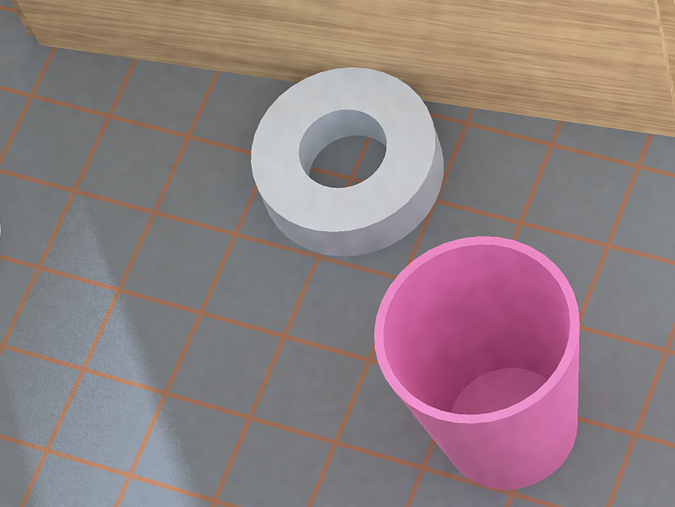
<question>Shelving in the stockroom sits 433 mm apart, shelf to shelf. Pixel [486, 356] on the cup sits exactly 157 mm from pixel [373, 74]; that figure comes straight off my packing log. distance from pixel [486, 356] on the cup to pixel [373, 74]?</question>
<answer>157 mm</answer>
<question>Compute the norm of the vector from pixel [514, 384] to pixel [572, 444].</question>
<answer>Approx. 40 mm</answer>
